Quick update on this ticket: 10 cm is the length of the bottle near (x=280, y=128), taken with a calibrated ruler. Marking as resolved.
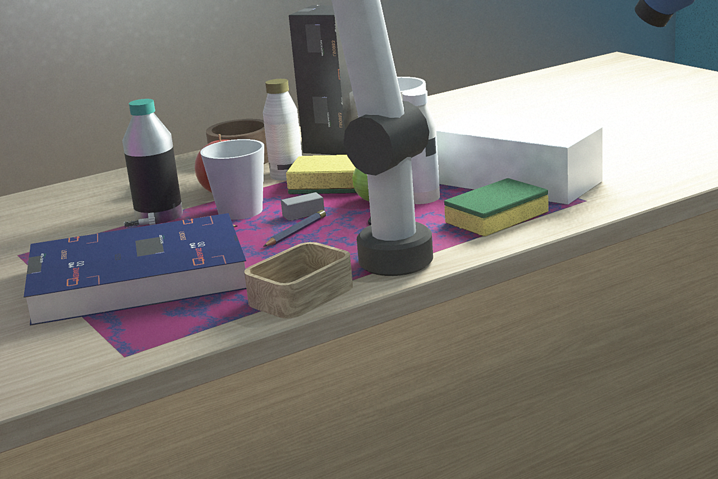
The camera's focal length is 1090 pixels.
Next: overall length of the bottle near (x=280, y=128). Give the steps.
Real size ~ 10.0 cm (given)
Answer: 10.0 cm
